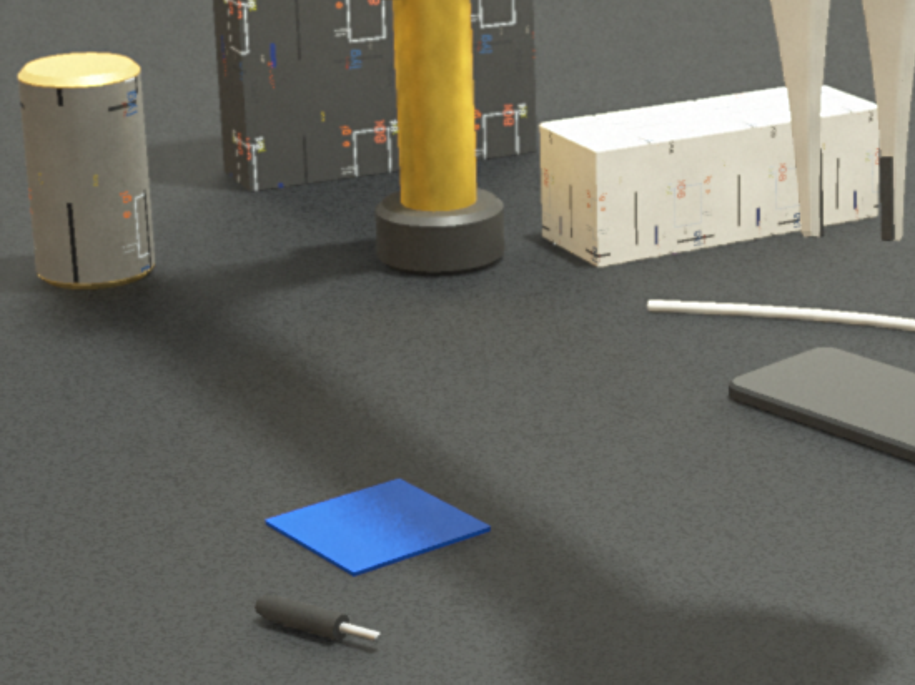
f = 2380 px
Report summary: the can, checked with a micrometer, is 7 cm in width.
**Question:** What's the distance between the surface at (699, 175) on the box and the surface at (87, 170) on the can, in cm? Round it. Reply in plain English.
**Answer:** 37 cm

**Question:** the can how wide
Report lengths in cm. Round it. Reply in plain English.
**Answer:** 7 cm

